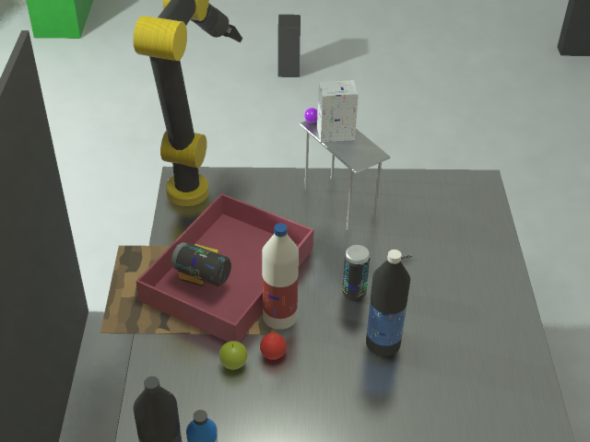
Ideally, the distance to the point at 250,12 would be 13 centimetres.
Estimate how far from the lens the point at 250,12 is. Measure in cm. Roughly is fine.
479
